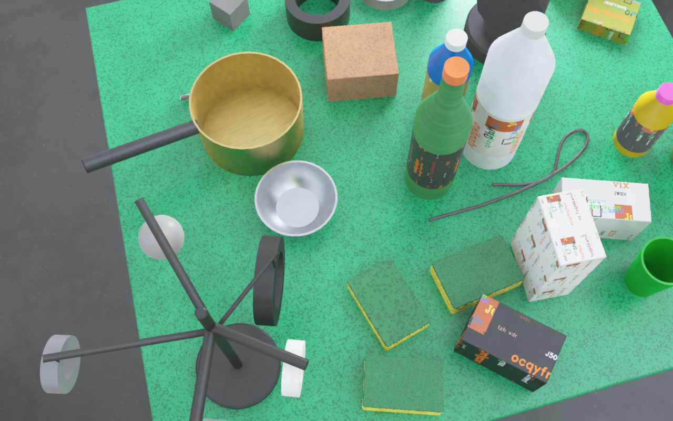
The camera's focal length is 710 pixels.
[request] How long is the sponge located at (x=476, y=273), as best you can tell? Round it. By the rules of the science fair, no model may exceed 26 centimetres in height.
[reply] About 12 centimetres, I think.
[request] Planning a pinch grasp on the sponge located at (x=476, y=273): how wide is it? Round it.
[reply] 7 centimetres wide.
